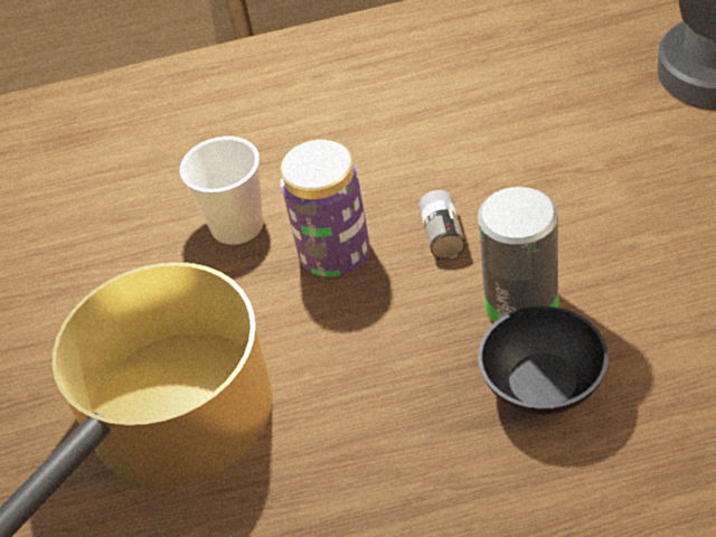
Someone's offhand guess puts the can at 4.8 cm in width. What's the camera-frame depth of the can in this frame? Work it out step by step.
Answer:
Real size ~ 6.5 cm
Edge pixels: (481, 257), (558, 251)
Apparent size = sqrt((558 - 481)**2 + (257 - 251)**2) = 77 px
Focal length ~ 1190 px
Depth = focal length * real size / apparent size = 1190 * 6.5 / 77 = 100.5 cm
